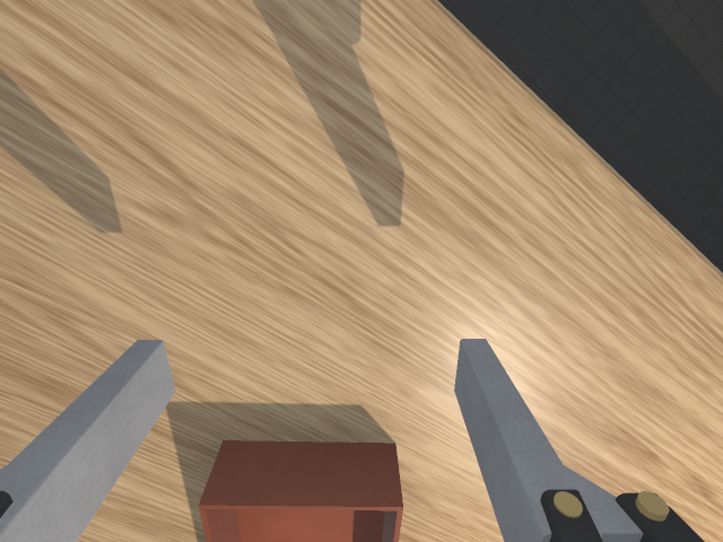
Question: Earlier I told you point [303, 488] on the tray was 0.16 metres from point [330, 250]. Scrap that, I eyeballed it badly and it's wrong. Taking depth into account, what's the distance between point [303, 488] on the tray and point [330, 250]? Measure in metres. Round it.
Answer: 0.11

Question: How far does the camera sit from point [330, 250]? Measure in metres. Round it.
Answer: 0.16

